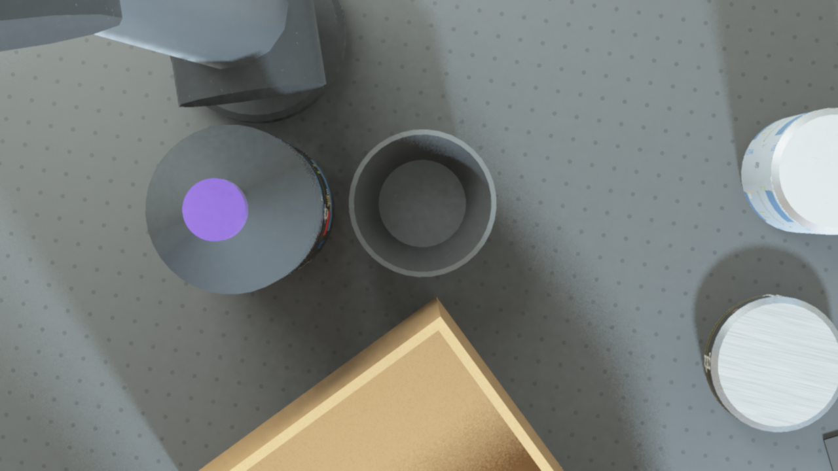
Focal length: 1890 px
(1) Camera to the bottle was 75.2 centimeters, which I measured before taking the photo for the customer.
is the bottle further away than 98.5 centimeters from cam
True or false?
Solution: false
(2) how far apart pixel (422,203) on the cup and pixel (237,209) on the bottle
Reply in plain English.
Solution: I get 26.7 centimeters.
